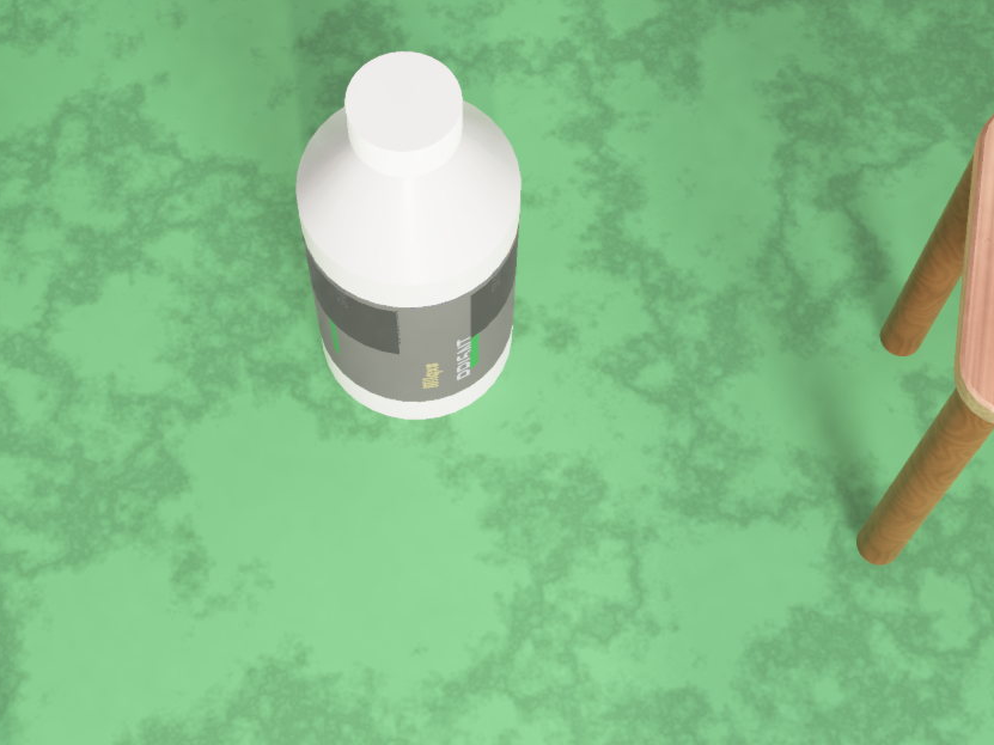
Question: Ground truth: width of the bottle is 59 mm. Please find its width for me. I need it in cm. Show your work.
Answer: Real size = 5.9 cm (from the question)
No estimate is needed, so the answer is 5.9 cm.
